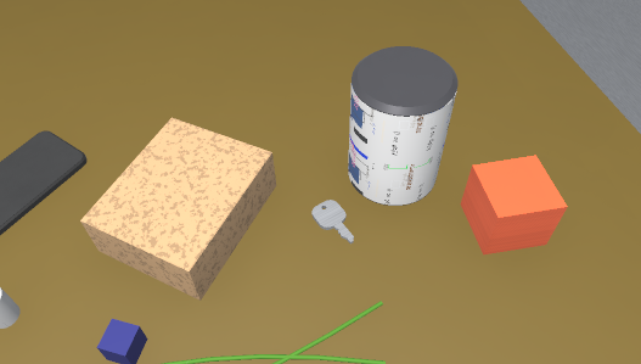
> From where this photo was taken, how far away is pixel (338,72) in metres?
Approximately 0.562 metres.
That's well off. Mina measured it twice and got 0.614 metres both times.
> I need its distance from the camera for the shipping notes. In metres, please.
That's 0.614 metres.
